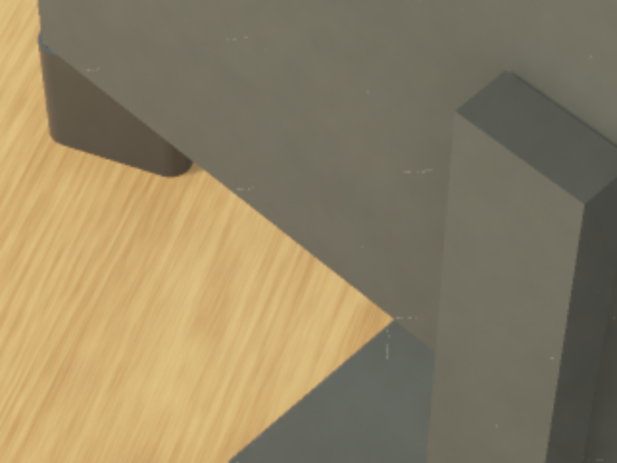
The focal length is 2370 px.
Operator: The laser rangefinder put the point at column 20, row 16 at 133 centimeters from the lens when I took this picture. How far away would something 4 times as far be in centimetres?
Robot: It works out to 532 centimeters.
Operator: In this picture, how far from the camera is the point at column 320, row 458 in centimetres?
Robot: The depth is 114.1 centimeters.
